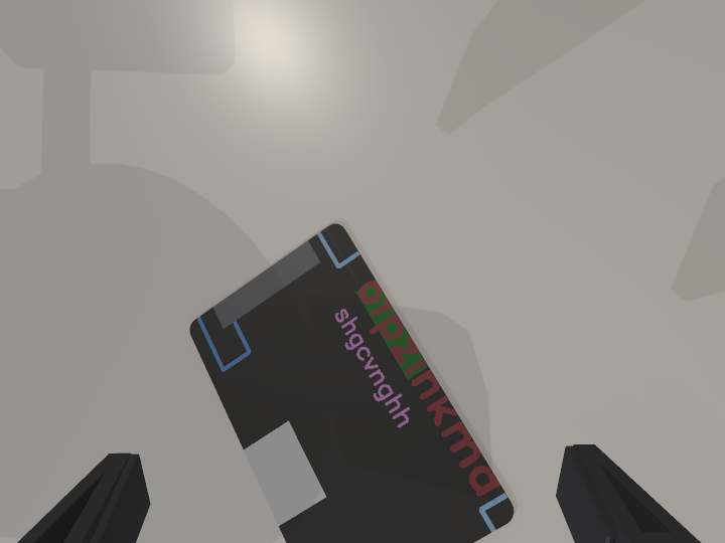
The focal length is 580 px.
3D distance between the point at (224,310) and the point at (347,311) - 4 centimeters.
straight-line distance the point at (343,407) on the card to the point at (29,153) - 14 centimeters.
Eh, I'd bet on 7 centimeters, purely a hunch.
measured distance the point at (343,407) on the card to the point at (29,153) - 14 centimeters.
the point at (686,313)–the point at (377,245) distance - 7 centimeters.
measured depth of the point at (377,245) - 16 centimeters.
